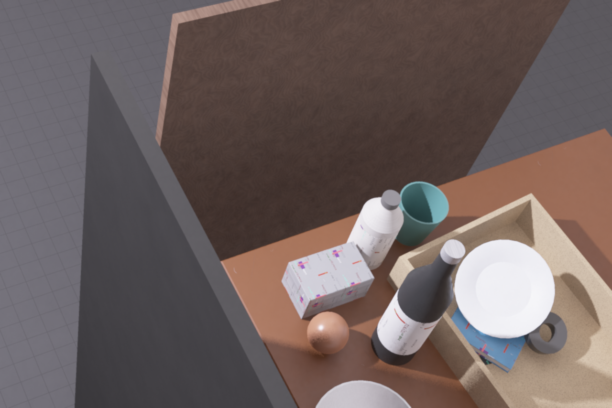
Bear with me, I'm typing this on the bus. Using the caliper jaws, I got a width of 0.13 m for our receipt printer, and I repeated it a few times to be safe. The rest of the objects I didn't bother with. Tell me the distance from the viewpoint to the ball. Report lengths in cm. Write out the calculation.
True size ≈ 6.4 cm
Endpoints: (307, 332), (348, 332)
Apparent size = 348 - 307 = 41 px
Focal length ≈ 980 px
Depth = focal length * true size / apparent size = 980 * 6.4 / 41 = 153.0 cm
